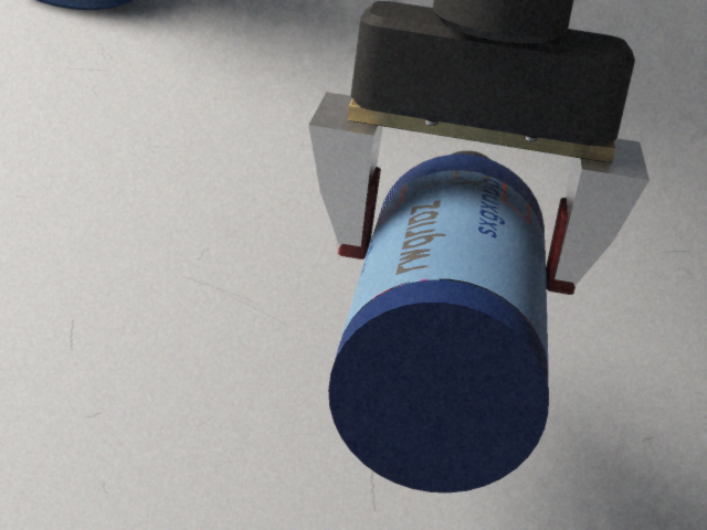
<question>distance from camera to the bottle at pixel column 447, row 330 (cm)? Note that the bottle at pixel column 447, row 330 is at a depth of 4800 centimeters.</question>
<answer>About 34.8 centimeters, going by the photo. Is 4800 centimeters a typo?</answer>
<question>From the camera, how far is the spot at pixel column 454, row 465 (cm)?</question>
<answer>36.6 centimeters</answer>
